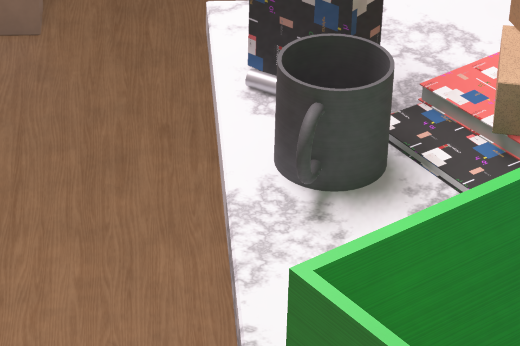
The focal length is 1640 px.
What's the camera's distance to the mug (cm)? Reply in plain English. It's roughly 112.2 centimetres from the lens.
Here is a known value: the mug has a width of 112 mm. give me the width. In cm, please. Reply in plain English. 11.2 centimetres, as you mentioned.
